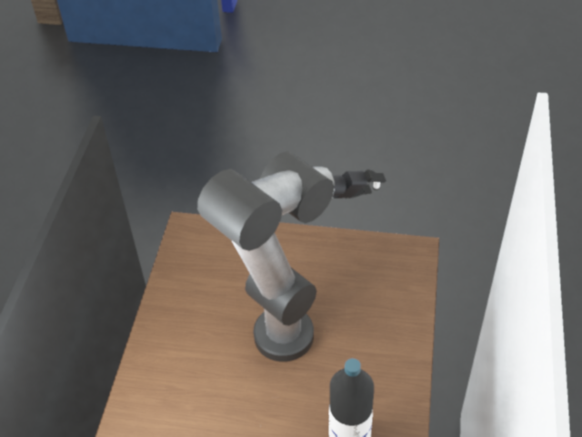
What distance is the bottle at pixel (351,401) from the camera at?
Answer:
I'd estimate 1.62 m.
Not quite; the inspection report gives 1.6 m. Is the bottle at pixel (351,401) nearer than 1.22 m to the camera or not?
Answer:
no
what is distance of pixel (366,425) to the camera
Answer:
1.68 m.
